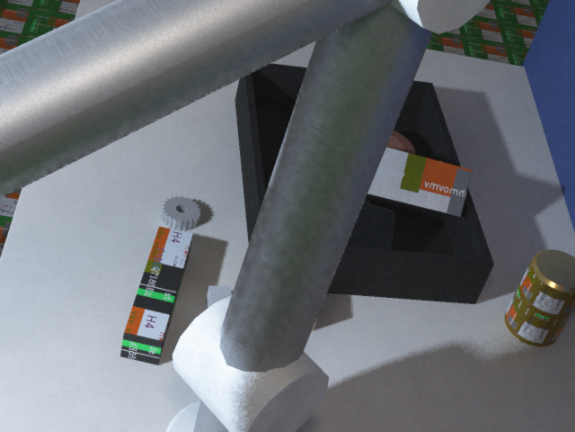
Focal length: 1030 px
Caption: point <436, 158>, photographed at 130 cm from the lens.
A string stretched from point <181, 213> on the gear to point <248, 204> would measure 8 cm.
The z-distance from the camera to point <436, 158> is 130 cm.
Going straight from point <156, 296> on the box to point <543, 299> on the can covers 40 cm.
